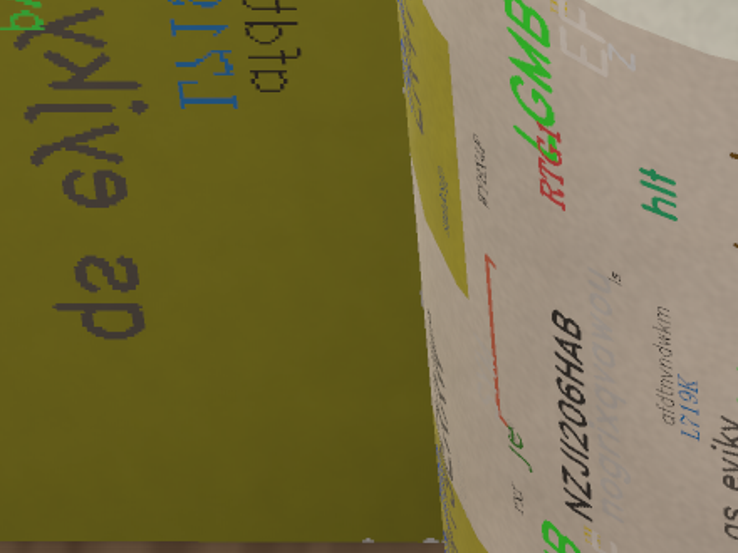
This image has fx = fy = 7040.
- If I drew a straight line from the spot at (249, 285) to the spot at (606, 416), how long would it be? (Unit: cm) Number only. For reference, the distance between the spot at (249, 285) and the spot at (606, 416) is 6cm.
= 6
